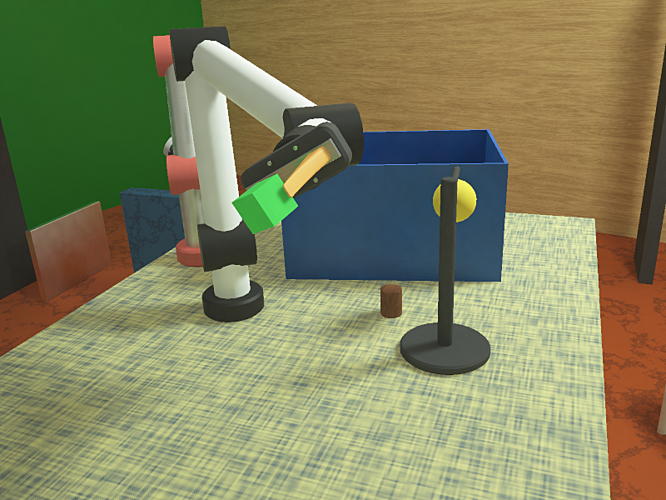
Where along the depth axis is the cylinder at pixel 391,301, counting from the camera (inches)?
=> 39.2
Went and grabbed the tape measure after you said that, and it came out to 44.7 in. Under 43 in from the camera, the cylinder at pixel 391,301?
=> Nope.
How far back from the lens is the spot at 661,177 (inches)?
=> 130.1
